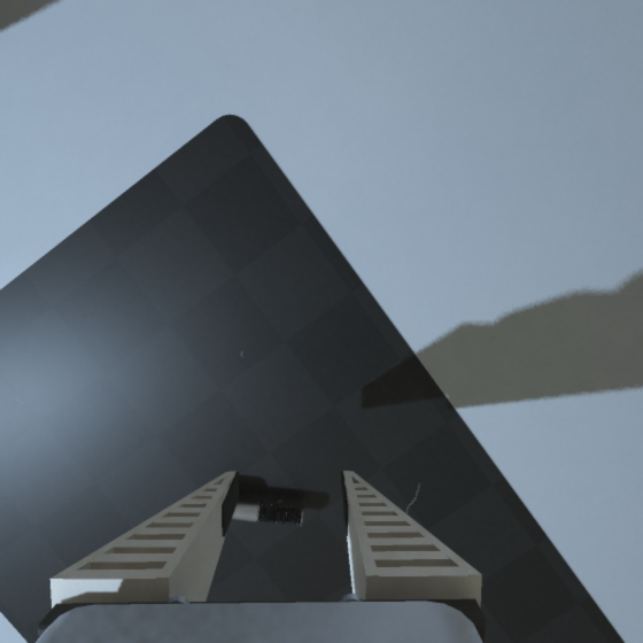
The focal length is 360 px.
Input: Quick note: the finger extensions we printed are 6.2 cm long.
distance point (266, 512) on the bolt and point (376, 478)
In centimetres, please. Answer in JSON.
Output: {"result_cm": 6}
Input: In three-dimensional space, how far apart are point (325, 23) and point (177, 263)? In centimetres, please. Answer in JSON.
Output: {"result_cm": 13.9}
